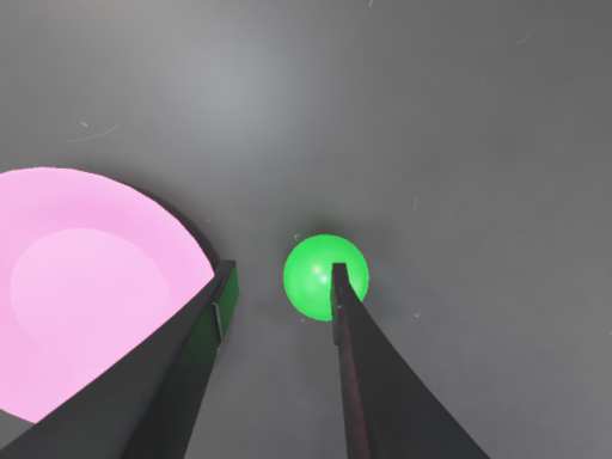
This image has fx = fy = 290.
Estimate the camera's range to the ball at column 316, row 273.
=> approx. 0.199 m
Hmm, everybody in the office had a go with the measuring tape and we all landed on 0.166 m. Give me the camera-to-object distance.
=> 0.166 m
